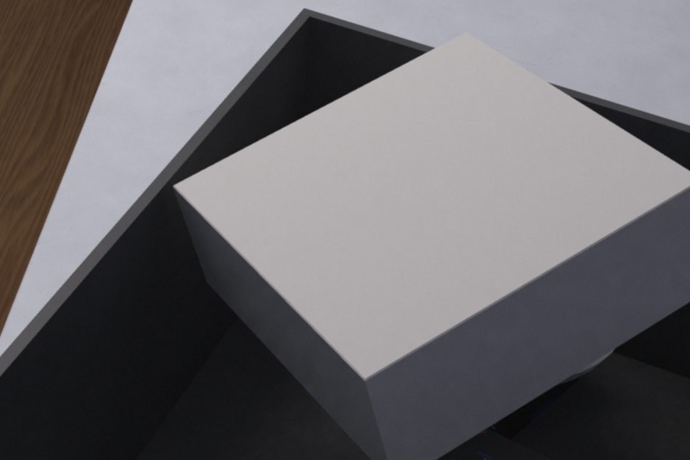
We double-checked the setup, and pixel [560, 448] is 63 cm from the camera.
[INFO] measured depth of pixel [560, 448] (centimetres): 63
